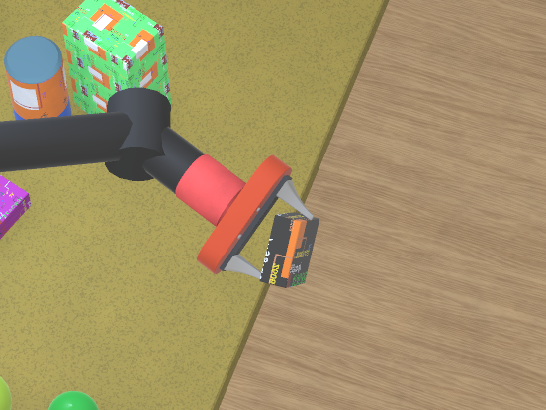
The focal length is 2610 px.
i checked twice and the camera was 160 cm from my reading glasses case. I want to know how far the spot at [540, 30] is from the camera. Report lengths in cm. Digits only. 406
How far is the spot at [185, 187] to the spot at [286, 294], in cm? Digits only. 114
